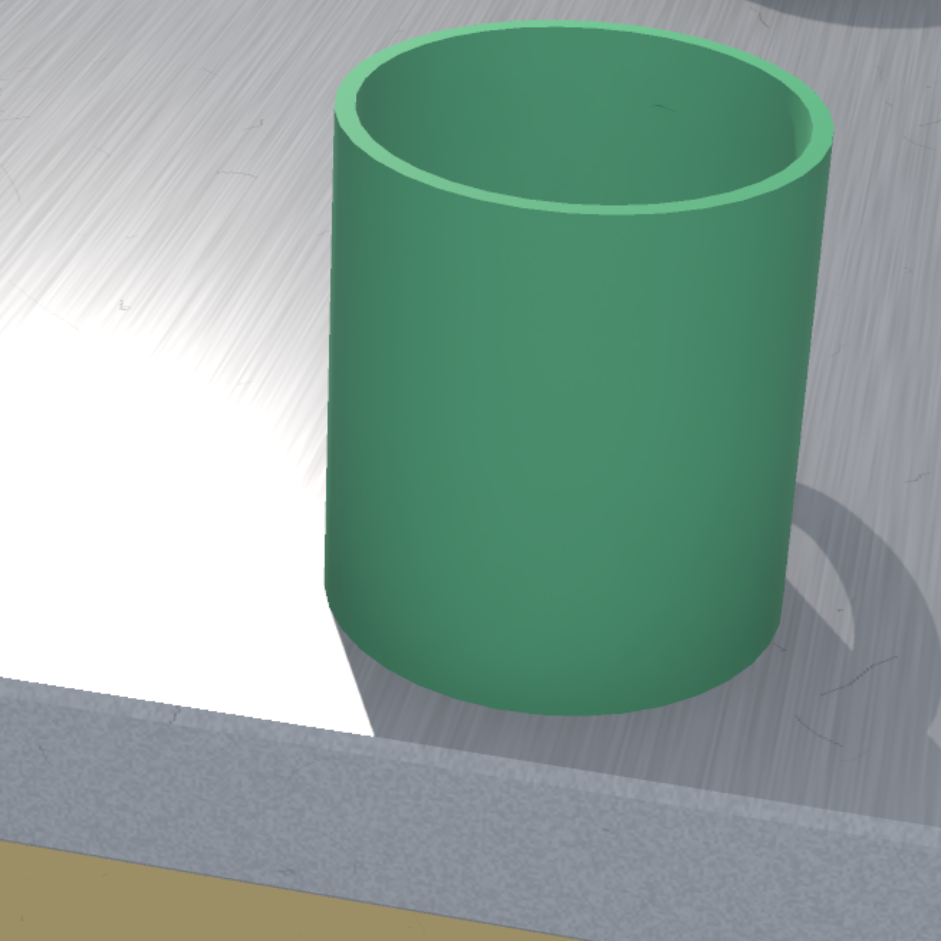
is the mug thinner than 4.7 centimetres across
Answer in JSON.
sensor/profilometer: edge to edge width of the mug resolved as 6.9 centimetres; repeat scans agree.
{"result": false}
